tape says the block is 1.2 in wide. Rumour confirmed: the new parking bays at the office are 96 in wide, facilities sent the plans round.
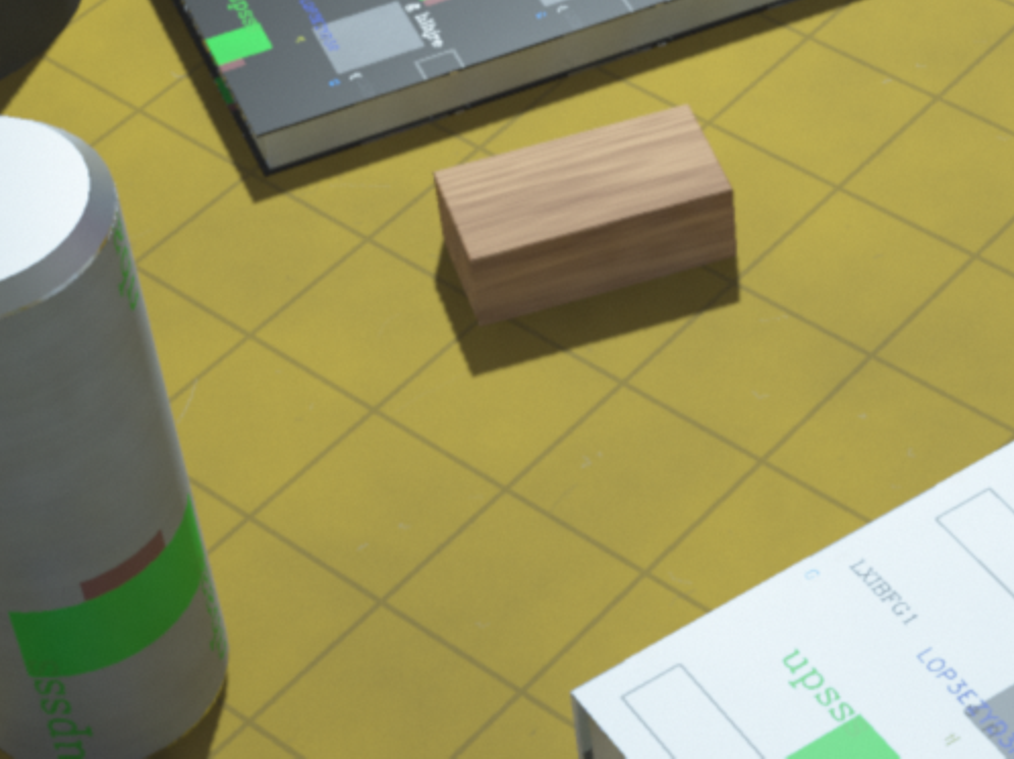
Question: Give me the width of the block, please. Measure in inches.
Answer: 1.2 in

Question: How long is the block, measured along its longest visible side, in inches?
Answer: approx. 2.1 in

